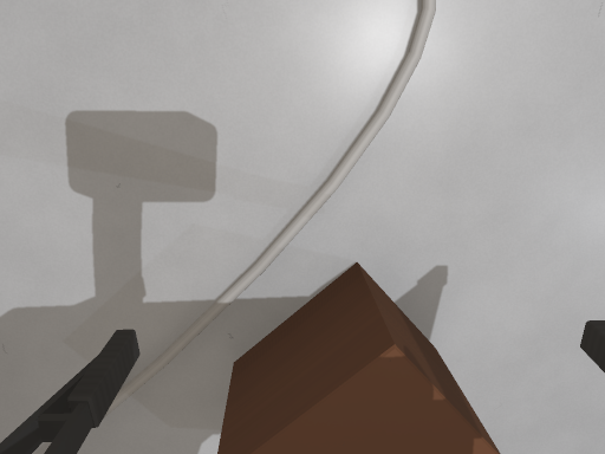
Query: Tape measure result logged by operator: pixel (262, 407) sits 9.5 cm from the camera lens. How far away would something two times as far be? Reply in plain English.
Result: Going by the figure you gave, it's 19 cm.
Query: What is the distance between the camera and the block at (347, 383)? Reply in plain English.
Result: That's 8.1 cm.
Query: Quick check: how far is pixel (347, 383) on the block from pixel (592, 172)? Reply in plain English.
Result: I get 8.9 cm.
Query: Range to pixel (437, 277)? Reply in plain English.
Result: It's 12.1 cm away.
